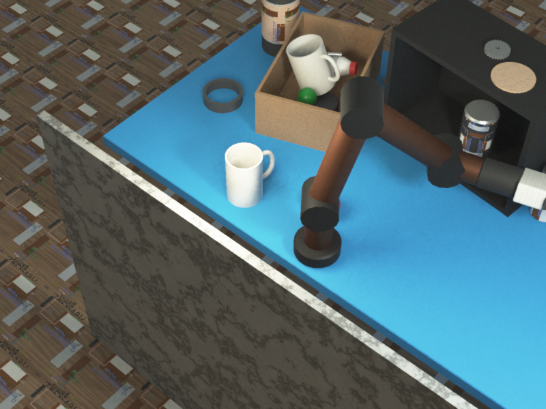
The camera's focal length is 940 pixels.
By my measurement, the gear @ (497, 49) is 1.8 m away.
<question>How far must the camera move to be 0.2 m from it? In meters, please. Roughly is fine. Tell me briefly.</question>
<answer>That would be 1.6 m.</answer>
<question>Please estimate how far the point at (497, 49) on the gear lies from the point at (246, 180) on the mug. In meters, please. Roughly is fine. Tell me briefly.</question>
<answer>I get 0.5 m.</answer>
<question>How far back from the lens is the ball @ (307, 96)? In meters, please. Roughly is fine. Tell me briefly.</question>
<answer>It's 2 m away.</answer>
